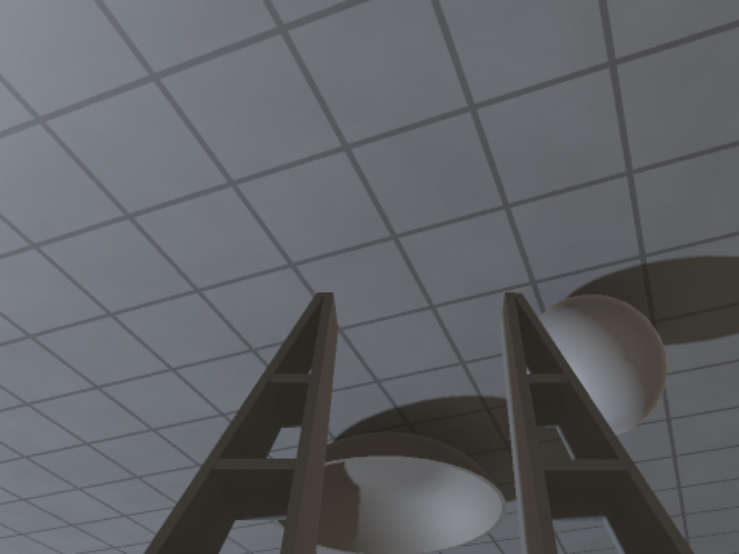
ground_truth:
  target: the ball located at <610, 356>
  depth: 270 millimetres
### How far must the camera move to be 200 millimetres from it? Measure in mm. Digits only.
70

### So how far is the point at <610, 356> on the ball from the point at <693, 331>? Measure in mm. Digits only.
95

